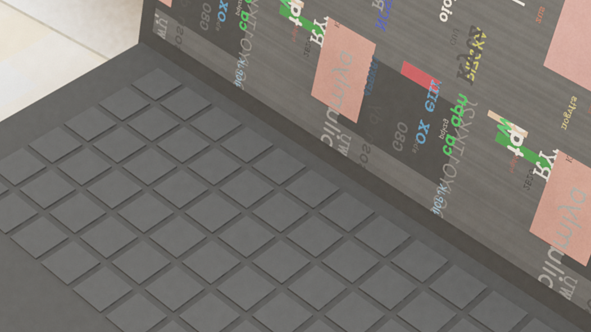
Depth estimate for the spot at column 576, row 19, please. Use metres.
0.419

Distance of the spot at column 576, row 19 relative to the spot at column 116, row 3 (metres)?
0.275

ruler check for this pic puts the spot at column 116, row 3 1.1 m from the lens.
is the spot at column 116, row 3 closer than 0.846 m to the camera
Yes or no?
No

